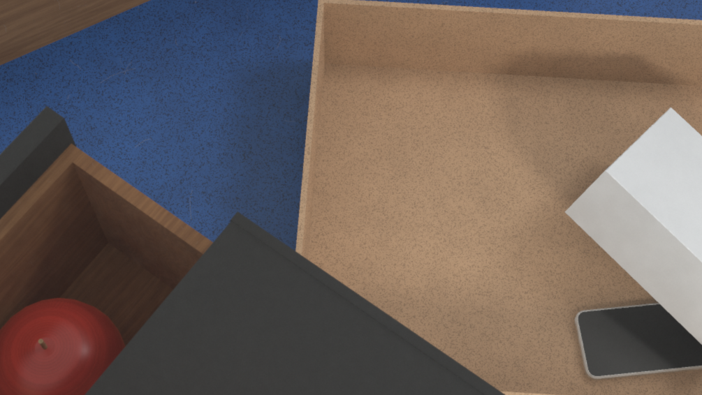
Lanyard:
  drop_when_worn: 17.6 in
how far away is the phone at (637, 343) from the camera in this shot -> 45.3 in
